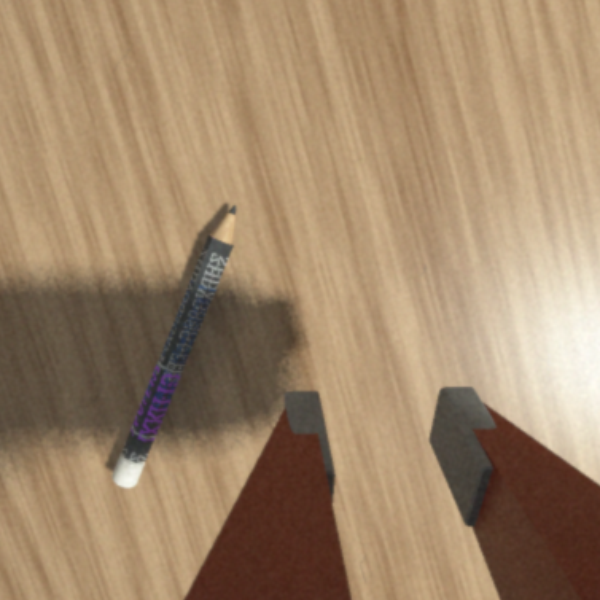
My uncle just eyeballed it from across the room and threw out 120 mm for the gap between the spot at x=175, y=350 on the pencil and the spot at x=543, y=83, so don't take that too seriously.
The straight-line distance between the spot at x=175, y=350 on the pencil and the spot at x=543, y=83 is 167 mm.
